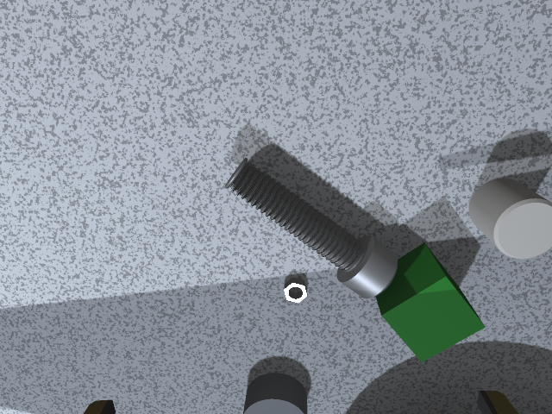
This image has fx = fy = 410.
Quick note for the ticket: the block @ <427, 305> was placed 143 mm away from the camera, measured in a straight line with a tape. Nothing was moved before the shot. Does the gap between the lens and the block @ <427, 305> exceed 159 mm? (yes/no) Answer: no
